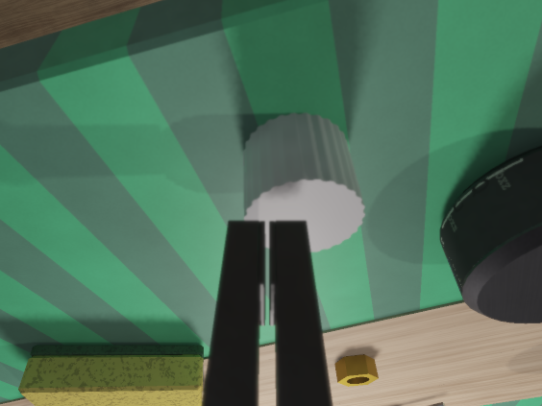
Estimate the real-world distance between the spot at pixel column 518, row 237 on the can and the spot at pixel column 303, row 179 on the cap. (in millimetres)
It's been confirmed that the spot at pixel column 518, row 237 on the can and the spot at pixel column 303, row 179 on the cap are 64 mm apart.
The Euclidean distance from the spot at pixel column 518, row 237 on the can to the spot at pixel column 303, row 179 on the cap measures 64 mm.

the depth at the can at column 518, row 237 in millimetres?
The distance from the camera to the can at column 518, row 237 is 108 mm.

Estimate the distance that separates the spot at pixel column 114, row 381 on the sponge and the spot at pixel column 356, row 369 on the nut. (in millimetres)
Measured point to point, the spot at pixel column 114, row 381 on the sponge and the spot at pixel column 356, row 369 on the nut are 133 mm apart.

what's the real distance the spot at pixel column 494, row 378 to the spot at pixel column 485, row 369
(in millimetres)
As the crow flies, the spot at pixel column 494, row 378 to the spot at pixel column 485, row 369 is 29 mm.

